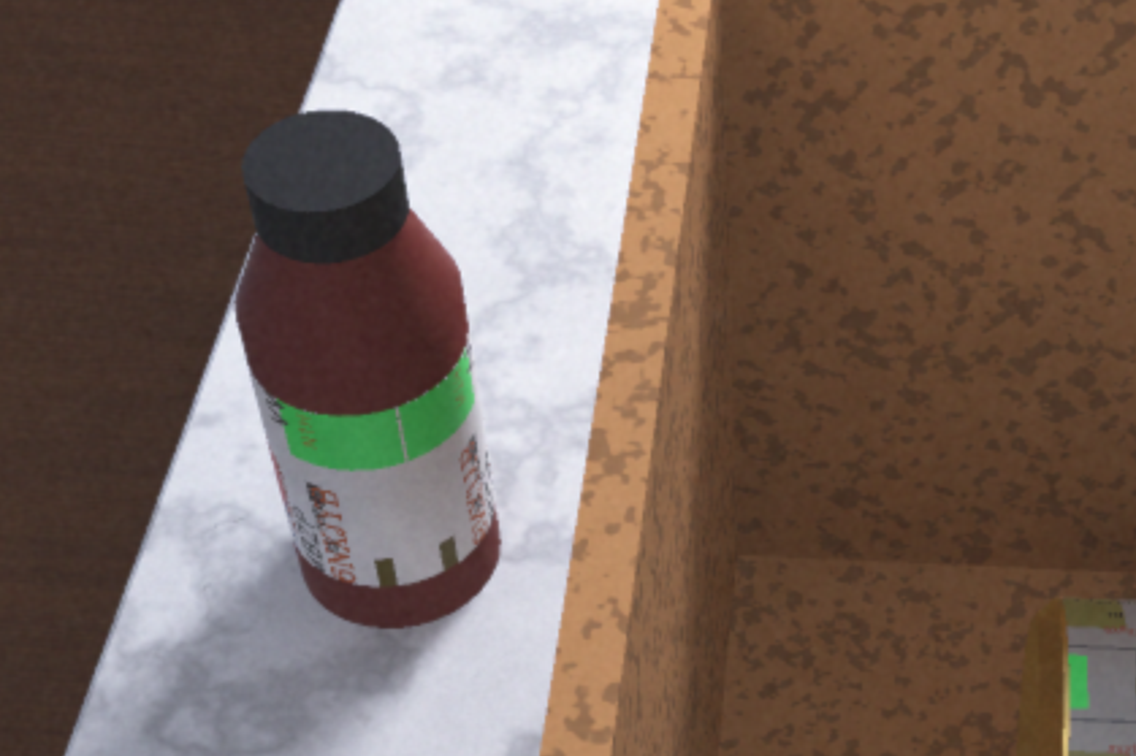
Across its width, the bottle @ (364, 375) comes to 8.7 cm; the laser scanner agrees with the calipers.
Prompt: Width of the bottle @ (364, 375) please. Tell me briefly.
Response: 8.7 cm

